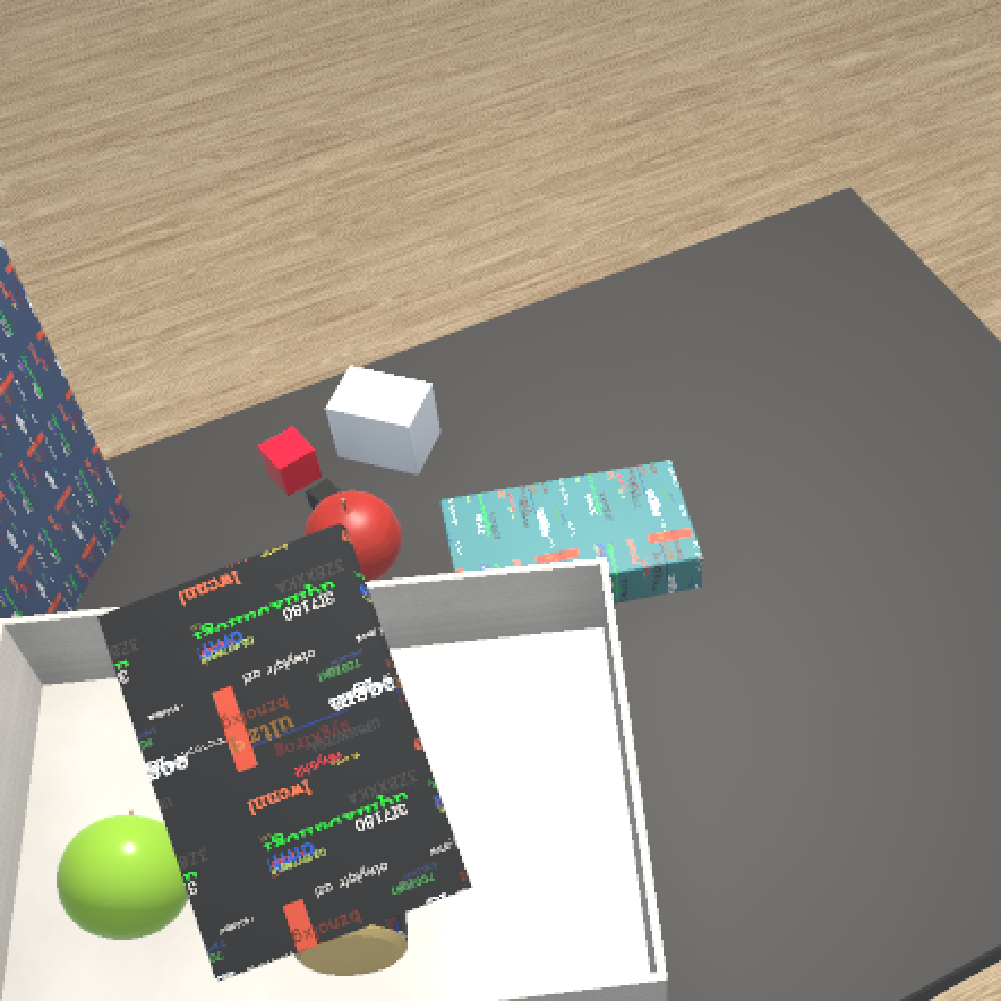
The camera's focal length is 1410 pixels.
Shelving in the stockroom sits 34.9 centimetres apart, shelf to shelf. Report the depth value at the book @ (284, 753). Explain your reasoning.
True size ≈ 21.9 cm
Edges: (217, 572), (344, 934)
Size in the image = √((344 - 217)² + (934 - 572)²) = 384 px
Depth = focal length · true size / size in the image = 1410 · 21.9 / 384 = 80.4 cm
